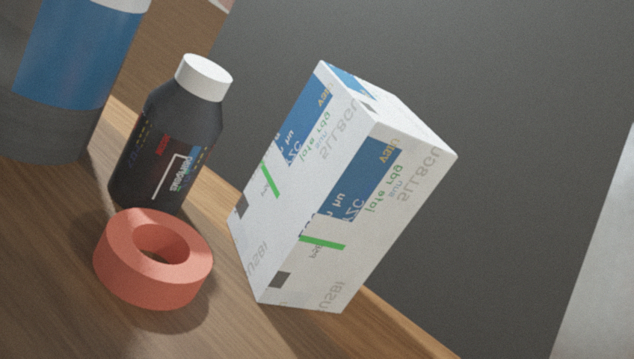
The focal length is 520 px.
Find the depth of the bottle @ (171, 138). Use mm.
About 295 mm

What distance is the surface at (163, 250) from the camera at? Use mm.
About 295 mm

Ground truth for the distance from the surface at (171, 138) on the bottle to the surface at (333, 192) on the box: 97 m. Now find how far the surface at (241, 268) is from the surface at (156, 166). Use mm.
About 82 mm

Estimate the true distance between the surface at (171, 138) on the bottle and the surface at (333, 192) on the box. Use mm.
About 97 mm, going by the photo. Is 97 m a typo?

